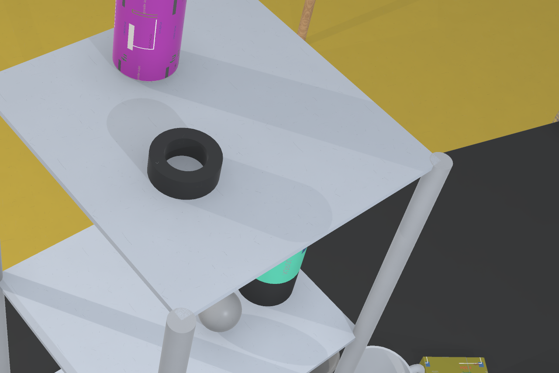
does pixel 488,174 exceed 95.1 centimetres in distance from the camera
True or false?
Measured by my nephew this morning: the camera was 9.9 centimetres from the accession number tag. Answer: True.
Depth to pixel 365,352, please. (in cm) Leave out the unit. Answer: 112.7
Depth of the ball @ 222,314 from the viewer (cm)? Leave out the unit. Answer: 87.6
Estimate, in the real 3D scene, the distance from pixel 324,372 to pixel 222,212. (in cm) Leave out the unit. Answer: 54.1
